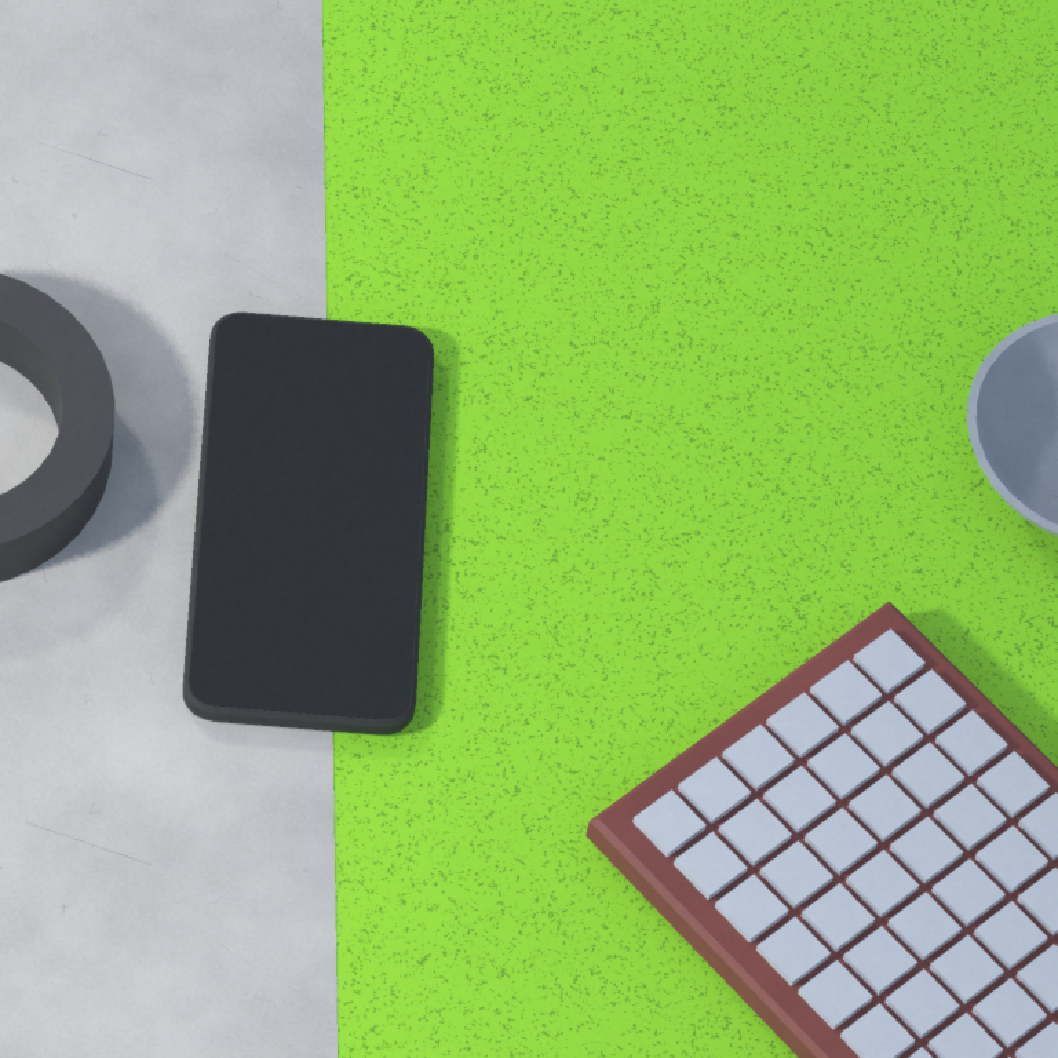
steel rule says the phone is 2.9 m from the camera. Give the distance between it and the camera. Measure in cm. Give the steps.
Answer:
Distance from the camera ~ 290.0 cm (from the question)
Answer: 290.0 cm
